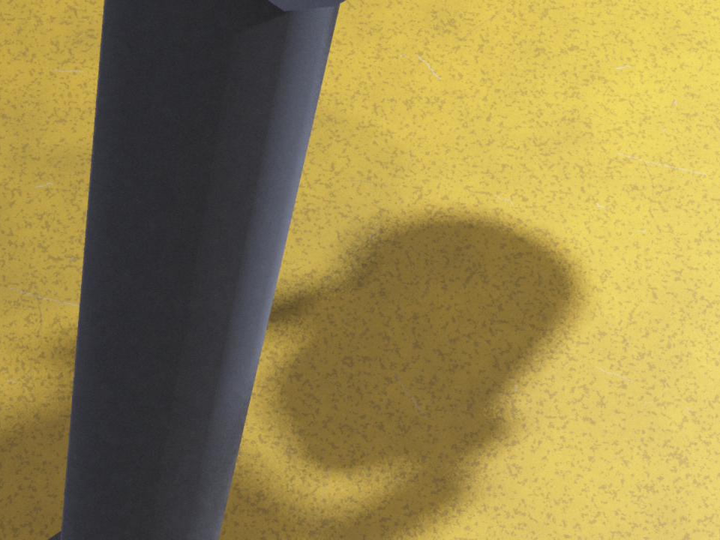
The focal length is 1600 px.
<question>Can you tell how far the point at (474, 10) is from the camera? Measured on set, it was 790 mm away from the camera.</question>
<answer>From what you told me, 790 mm.</answer>
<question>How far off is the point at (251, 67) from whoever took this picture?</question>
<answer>That's 258 mm.</answer>
